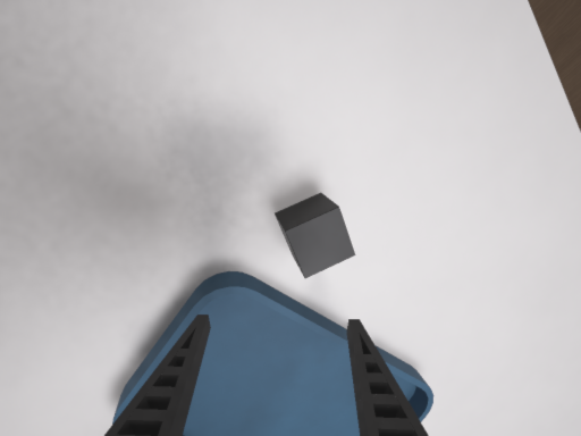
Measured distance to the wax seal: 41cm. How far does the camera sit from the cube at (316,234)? Depth: 17.3cm.
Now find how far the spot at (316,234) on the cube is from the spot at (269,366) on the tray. They're about 11.5cm apart.
